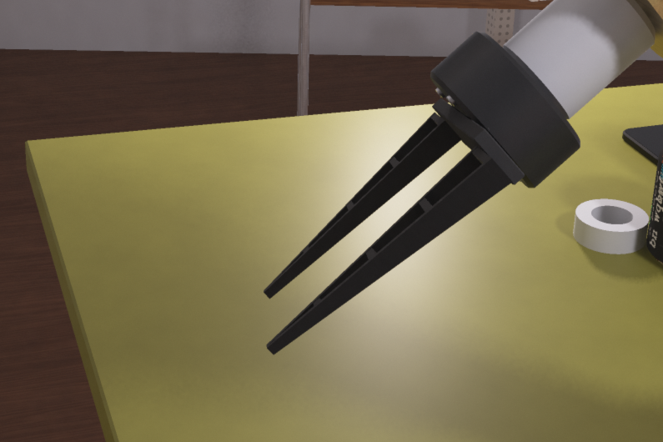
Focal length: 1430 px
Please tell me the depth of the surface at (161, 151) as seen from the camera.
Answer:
approximately 120.5cm
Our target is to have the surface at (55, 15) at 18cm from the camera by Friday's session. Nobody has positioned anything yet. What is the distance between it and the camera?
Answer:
approximately 399cm
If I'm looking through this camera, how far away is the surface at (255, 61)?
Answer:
approximately 400.8cm
